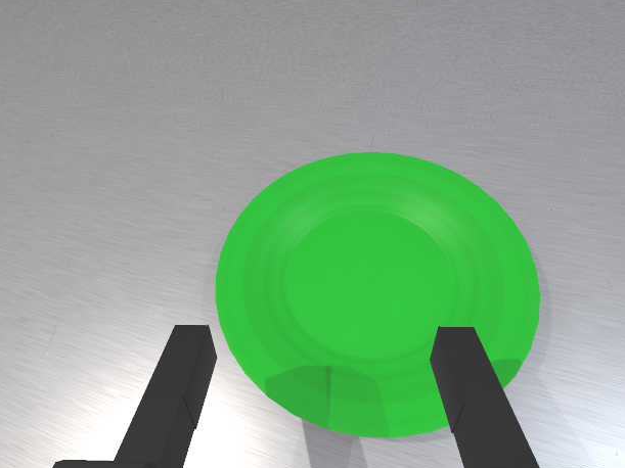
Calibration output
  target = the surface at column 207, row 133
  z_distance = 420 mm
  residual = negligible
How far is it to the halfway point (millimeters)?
210
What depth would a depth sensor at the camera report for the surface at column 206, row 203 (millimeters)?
355
